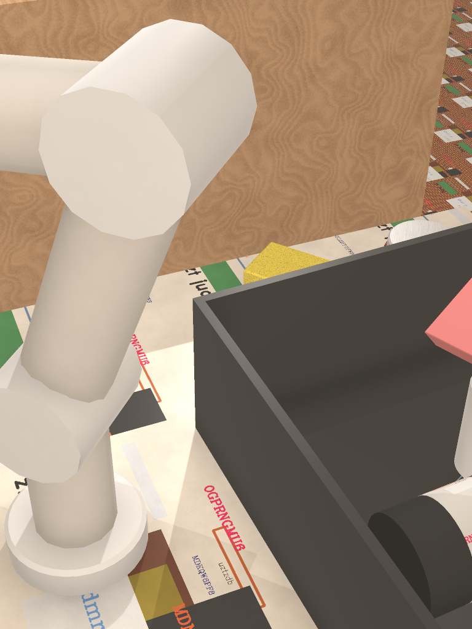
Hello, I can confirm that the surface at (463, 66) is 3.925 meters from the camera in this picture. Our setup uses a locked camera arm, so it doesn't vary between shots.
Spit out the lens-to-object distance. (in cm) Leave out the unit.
392.5
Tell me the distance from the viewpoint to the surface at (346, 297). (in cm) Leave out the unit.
98.6
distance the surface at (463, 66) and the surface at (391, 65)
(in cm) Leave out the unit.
278.7
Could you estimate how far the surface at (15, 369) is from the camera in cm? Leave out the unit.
73.7
